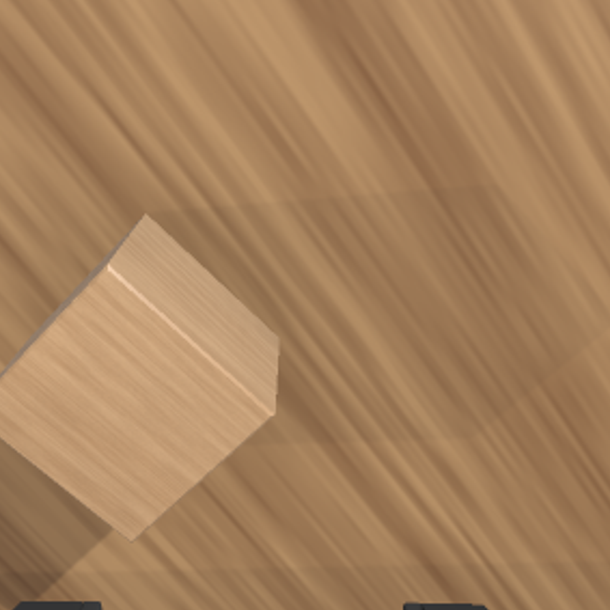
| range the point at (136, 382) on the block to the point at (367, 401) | 8 centimetres. |
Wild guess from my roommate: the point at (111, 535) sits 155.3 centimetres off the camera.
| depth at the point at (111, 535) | 25.3 centimetres. |
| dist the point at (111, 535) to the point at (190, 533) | 2.5 centimetres. |
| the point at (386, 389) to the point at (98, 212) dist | 9.3 centimetres. |
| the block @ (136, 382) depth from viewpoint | 18.3 centimetres. |
